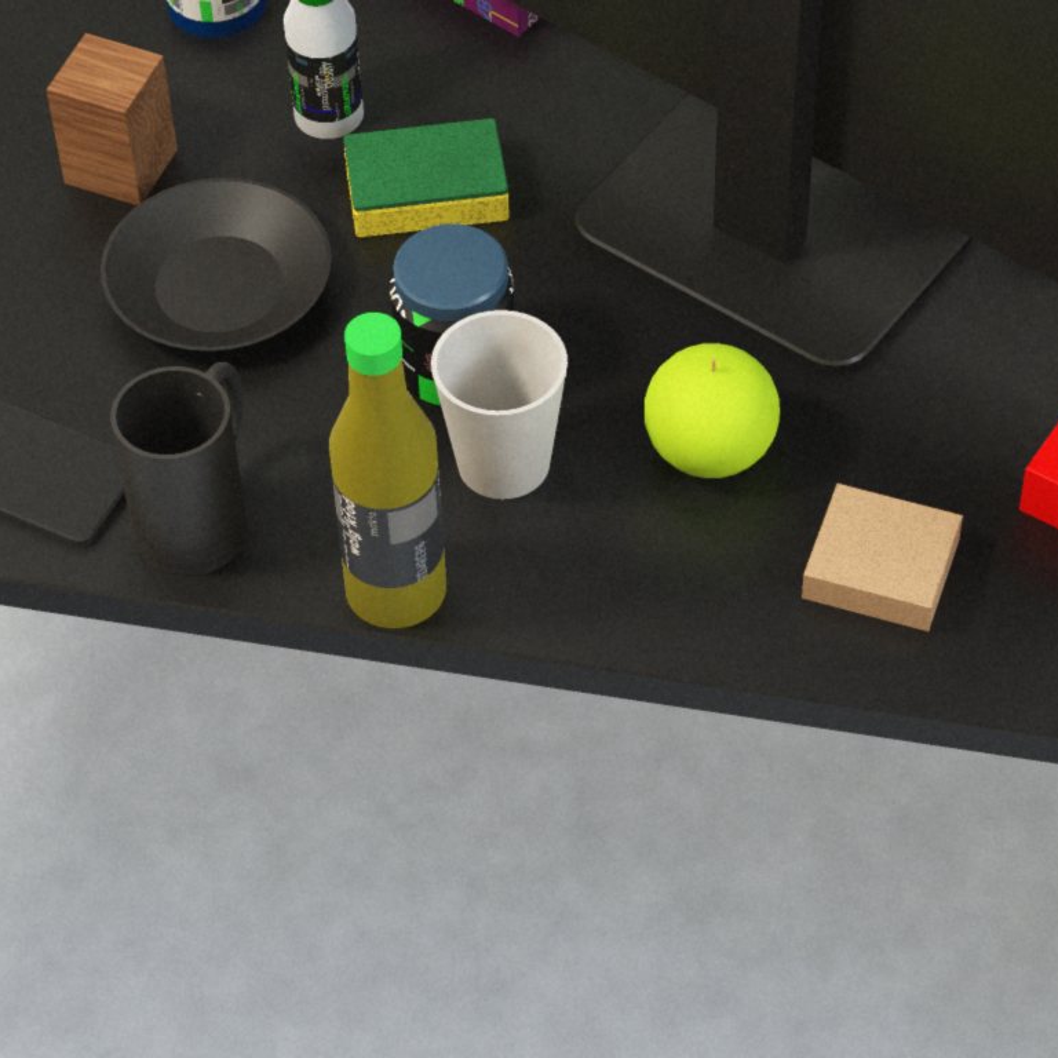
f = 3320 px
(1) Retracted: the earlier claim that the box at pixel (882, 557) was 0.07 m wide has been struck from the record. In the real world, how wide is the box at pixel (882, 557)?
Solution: Around 0.08 m across.
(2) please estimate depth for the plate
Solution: Approximately 2.11 m.
